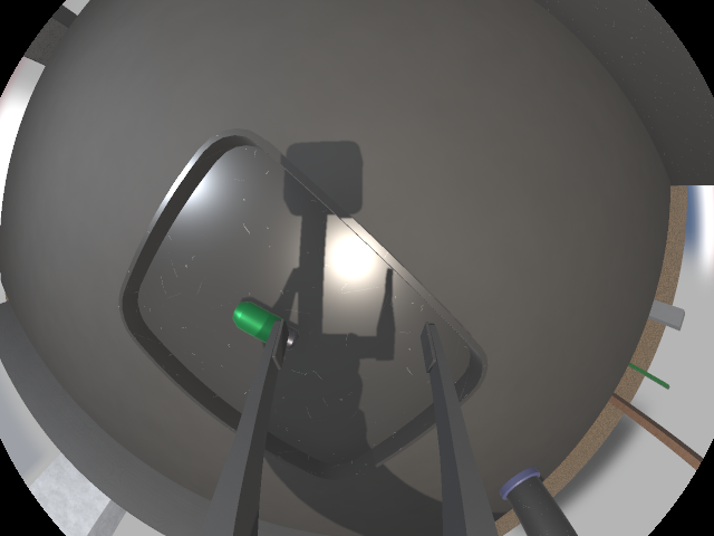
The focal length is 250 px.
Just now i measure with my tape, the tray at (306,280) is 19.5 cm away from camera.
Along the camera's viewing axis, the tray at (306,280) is 19.5 cm out.
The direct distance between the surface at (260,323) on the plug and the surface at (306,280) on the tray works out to 5 cm.
